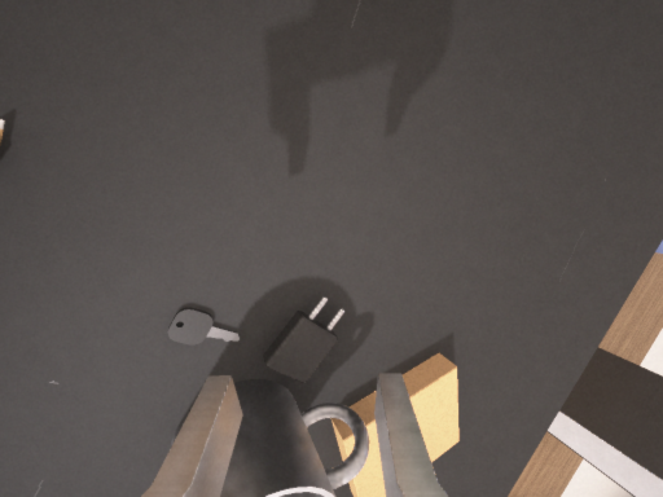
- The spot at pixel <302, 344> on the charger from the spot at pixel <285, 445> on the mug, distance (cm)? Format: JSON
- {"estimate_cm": 5.7}
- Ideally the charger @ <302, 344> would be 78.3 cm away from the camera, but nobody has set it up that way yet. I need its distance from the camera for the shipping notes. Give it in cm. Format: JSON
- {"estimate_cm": 19}
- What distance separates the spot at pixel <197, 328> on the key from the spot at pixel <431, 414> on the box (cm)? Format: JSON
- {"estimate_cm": 23.4}
